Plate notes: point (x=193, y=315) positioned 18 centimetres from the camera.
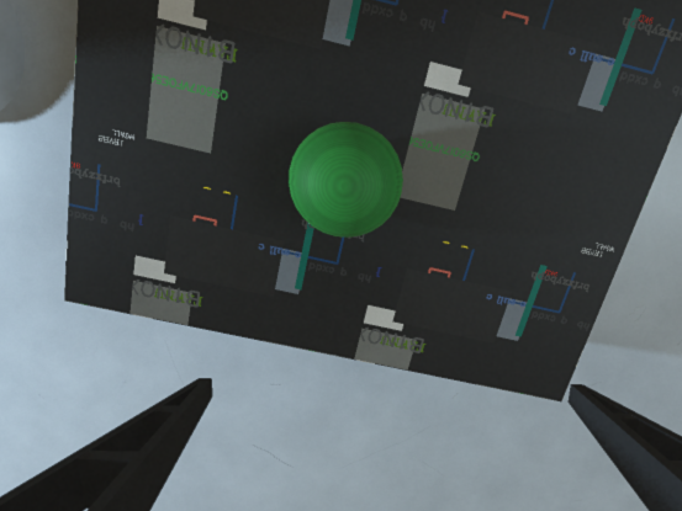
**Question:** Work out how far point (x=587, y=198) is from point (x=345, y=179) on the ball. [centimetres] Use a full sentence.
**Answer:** The vector from point (x=345, y=179) on the ball to point (x=587, y=198) has a length of 10.8 centimetres.

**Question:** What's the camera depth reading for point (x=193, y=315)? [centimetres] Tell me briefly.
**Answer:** Measured from the camera, point (x=193, y=315) is 18 centimetres away.

